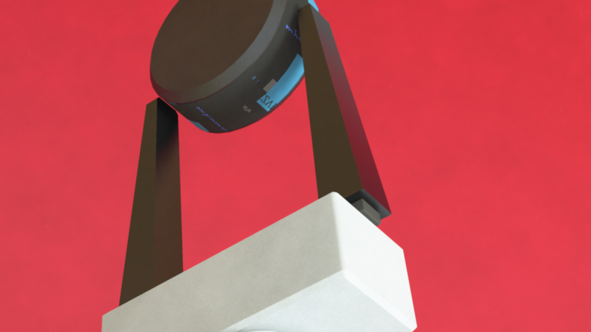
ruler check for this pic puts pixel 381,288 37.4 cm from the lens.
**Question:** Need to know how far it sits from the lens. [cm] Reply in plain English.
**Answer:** According to the information above, 37.4 cm.

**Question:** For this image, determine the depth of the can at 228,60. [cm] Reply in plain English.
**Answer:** It's 47 cm away.

